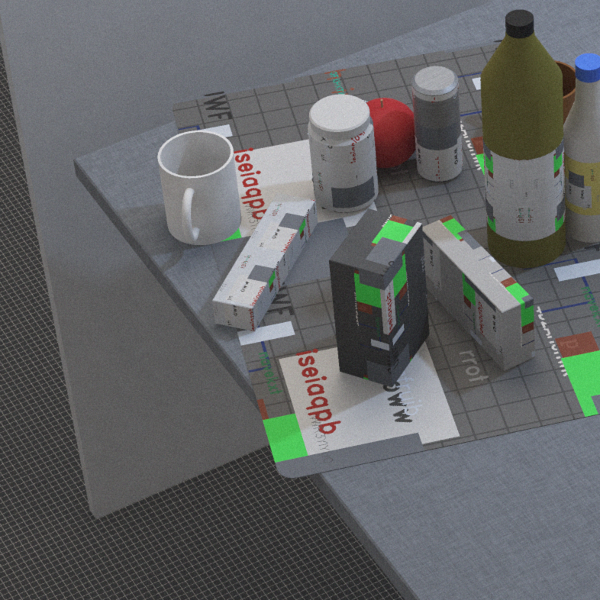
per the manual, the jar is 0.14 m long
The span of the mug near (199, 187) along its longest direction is 0.13 m.
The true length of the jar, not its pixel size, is 0.14 m.
